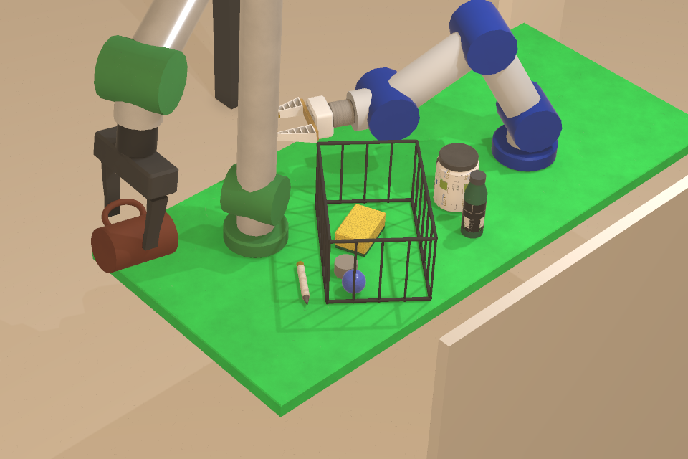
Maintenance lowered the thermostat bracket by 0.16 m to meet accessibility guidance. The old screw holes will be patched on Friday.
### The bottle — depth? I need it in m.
2.88 m

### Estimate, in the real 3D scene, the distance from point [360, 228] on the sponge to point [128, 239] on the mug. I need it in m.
0.69 m

